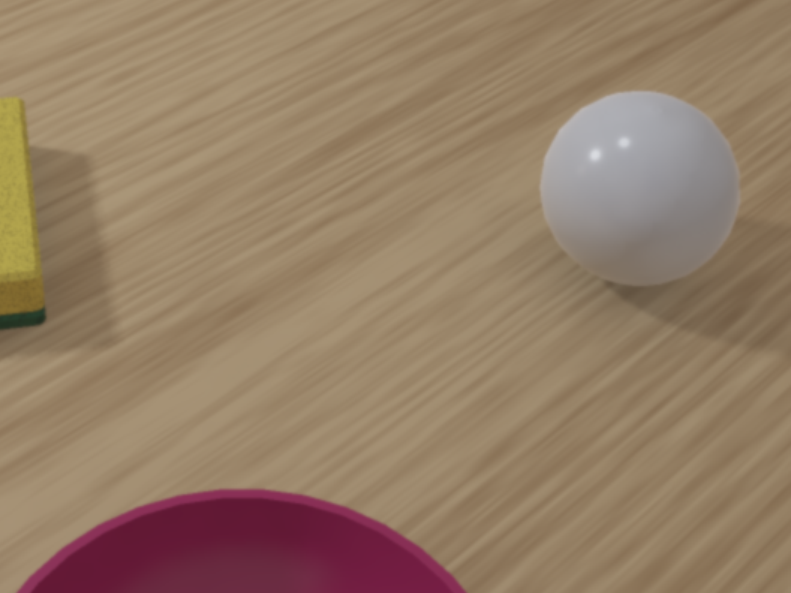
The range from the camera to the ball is 0.468 m.
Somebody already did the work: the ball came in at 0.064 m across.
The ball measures 0.064 m across.
